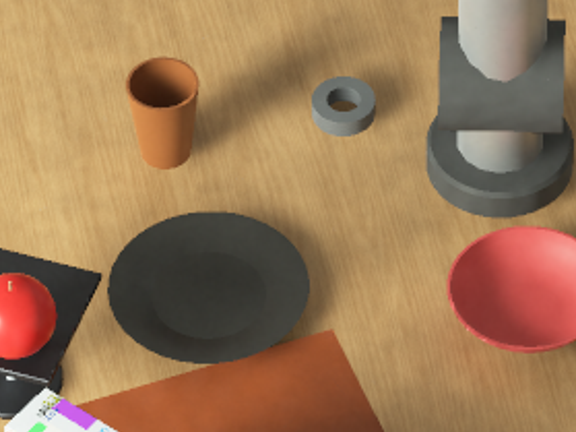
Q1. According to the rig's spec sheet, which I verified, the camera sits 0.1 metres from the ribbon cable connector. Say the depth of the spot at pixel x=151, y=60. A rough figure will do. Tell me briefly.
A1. It's 4.5 metres away.

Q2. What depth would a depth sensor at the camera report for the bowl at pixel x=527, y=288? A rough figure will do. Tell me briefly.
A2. The depth is 4.4 metres.

